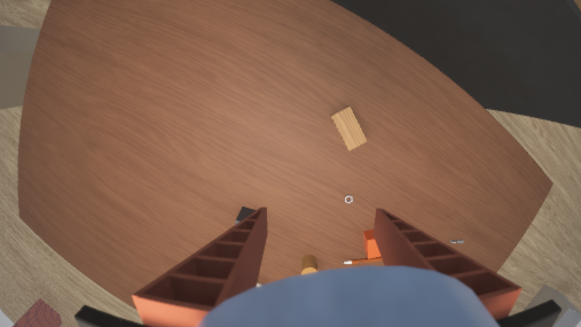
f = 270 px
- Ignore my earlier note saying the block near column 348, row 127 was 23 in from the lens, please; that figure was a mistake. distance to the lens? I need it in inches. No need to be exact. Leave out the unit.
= 15
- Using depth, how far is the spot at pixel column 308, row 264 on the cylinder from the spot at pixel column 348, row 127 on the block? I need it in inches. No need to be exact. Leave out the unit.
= 9
